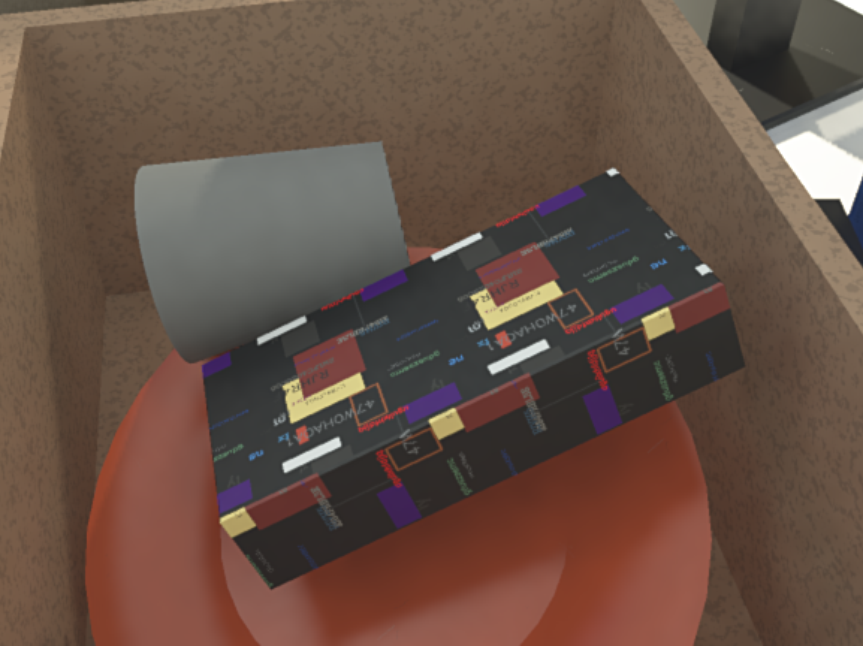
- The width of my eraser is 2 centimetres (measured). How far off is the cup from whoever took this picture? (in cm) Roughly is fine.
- 38 centimetres
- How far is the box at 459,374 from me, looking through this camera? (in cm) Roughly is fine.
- 34 centimetres
